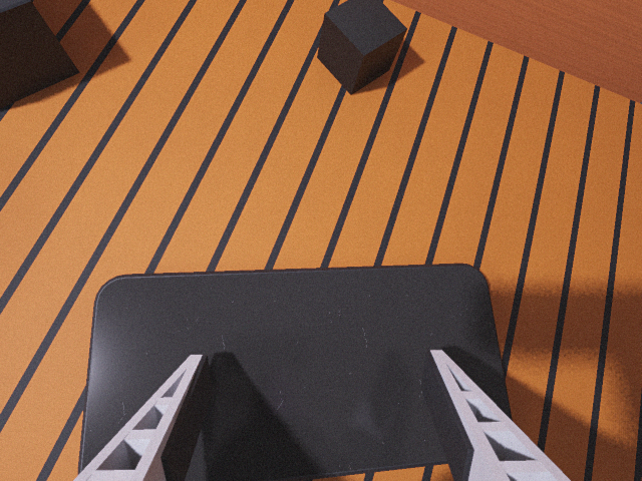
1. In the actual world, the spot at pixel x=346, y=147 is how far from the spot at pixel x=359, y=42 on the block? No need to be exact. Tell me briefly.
Roughly 2 inches in a straight line.
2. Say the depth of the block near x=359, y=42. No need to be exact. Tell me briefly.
Approximately 6 inches.
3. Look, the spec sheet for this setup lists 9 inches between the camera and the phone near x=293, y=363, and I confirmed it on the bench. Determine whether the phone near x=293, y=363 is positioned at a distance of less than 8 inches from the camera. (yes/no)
No.
